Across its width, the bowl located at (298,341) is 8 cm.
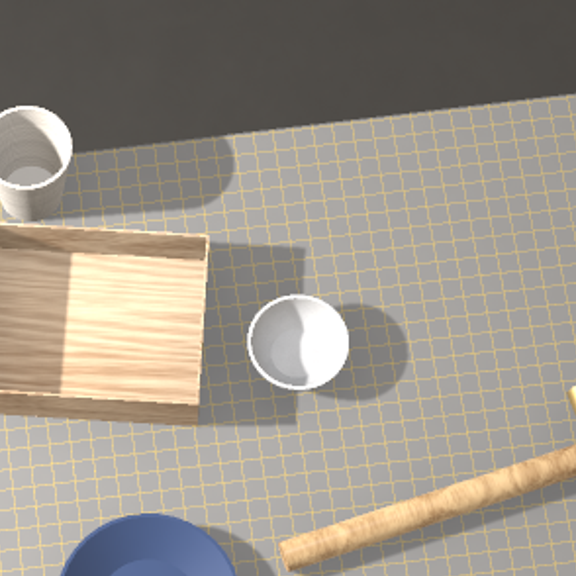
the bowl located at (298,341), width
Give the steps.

Real size ~ 8.0 cm (given)
So the width is 8.0 cm.
